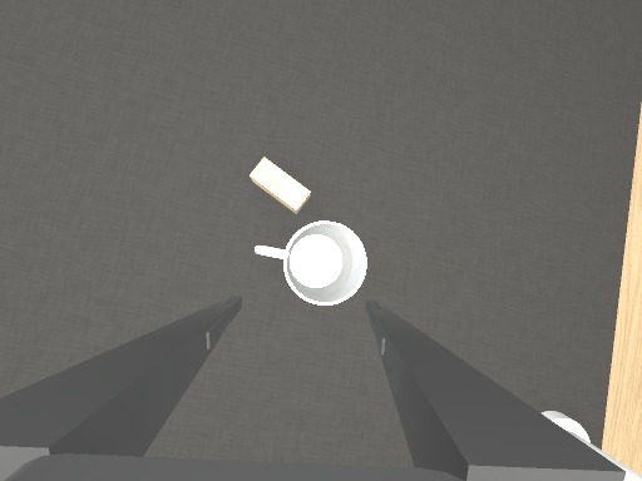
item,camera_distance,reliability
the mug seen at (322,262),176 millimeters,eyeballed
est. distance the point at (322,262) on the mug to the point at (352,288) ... 108 millimeters
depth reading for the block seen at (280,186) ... 315 millimeters
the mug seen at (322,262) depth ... 336 millimeters
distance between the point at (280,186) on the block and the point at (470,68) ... 378 millimeters
